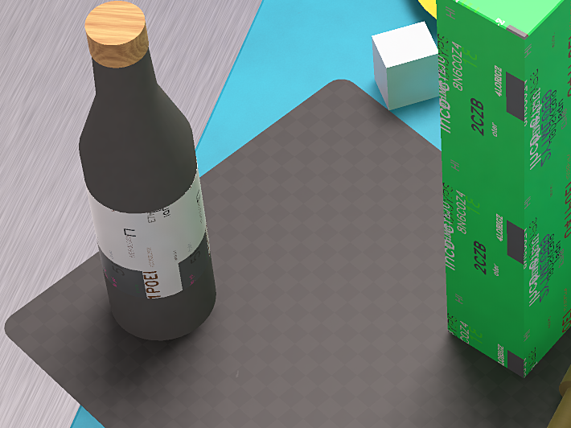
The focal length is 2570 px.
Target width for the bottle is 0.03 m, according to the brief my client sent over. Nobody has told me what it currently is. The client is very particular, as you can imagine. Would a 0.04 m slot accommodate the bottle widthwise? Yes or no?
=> no
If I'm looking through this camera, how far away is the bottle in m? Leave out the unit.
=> 1.33
